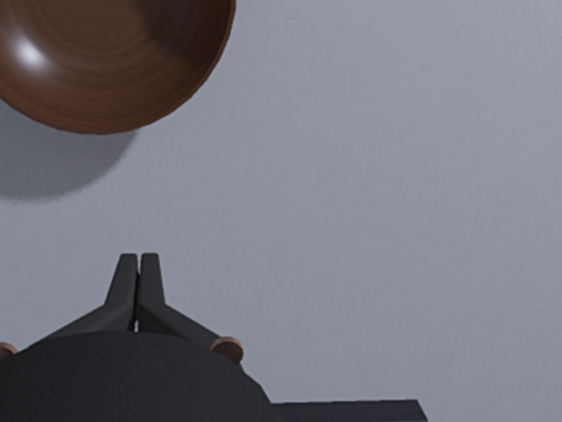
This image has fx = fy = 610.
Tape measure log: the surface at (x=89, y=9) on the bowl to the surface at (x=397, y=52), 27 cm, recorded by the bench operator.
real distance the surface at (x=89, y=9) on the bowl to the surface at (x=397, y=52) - 27 cm
